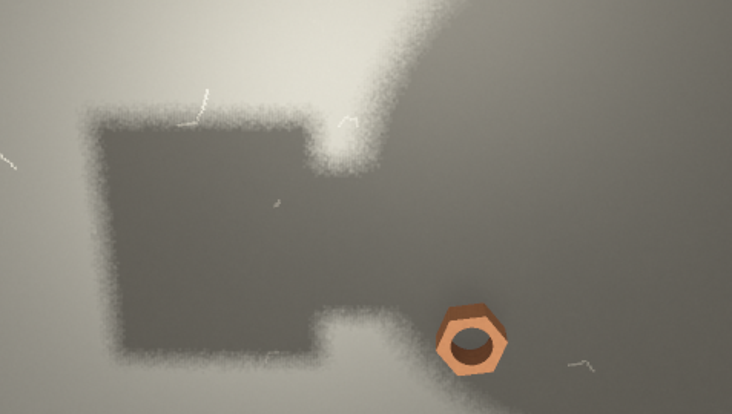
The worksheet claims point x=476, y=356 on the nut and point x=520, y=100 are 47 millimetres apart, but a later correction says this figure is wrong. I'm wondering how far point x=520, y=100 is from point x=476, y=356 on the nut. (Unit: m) ~0.041 meters
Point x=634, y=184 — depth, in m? ~0.134 meters
